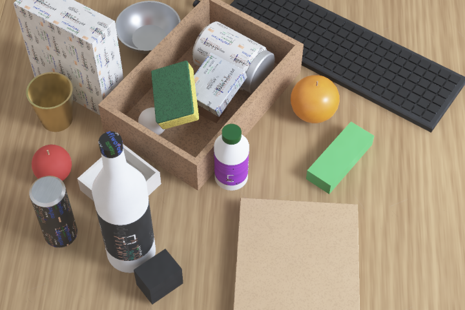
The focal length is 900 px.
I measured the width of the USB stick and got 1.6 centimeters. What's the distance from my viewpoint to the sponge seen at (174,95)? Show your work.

Physical size ≈ 6.9 cm
Endpoints: (153, 97), (195, 92)
Size in the image = √((195 - 153)² + (97 - 92)²) = 42 px
Distance from the camera = focal length × physical size / size in the image = 900 × 6.9 / 42 = 147.9 cm
